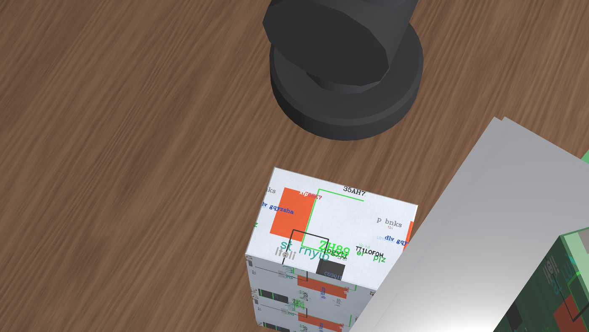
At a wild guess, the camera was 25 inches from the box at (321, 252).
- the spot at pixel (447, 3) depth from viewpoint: 33 inches
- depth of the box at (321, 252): 23 inches
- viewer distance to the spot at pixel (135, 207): 30 inches
